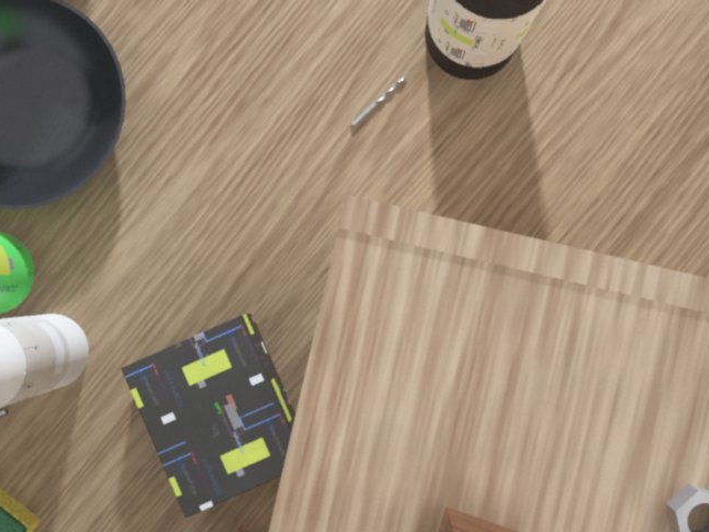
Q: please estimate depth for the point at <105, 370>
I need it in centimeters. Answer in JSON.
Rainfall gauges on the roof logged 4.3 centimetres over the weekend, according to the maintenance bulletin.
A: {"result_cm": 64.9}
